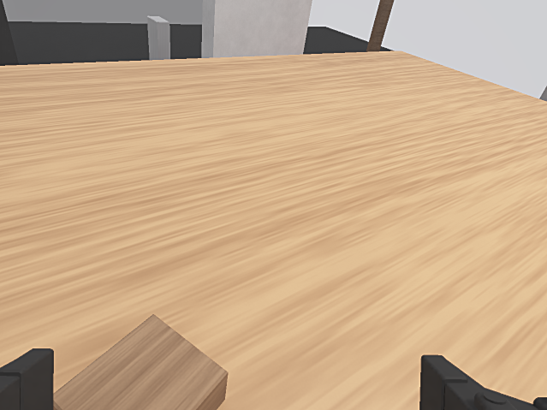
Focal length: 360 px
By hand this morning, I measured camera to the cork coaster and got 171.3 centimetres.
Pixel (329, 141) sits 36.5 centimetres from the camera.
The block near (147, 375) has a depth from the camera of 13 centimetres.
